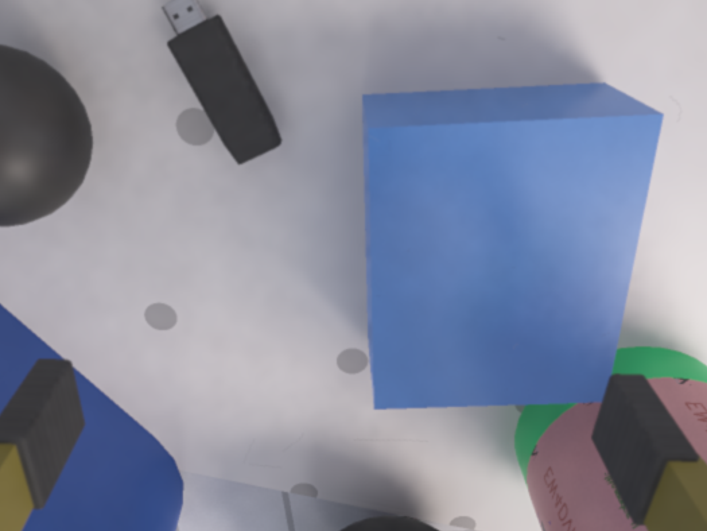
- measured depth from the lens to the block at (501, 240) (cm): 13.8
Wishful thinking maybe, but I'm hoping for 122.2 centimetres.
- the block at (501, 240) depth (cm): 13.8
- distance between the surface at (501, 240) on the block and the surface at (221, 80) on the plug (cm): 7.4
